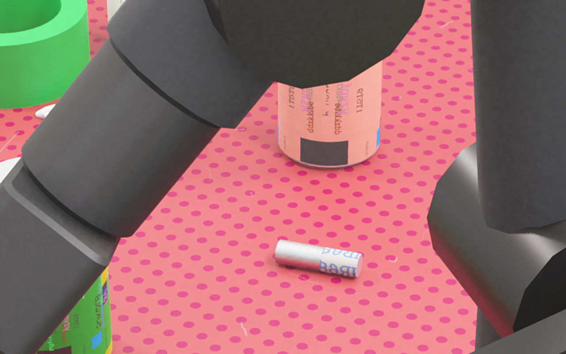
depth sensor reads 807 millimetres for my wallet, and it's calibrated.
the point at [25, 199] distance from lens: 763 millimetres
